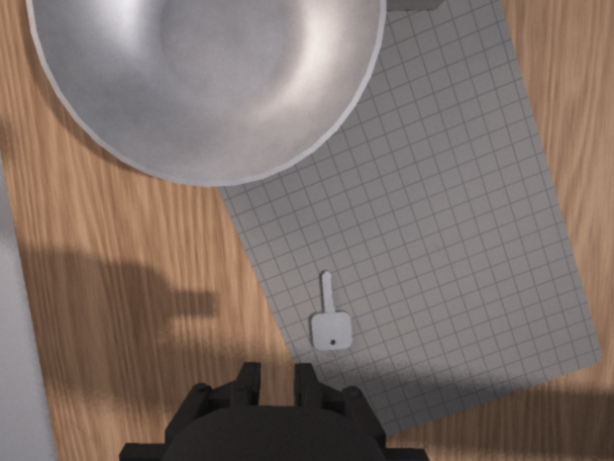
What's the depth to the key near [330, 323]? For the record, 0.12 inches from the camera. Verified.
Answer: About 10.4 inches, going by the photo. Is 0.12 inches a typo?
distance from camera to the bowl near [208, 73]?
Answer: 9.1 inches.
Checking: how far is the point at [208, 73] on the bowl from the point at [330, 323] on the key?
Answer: 7.1 inches.
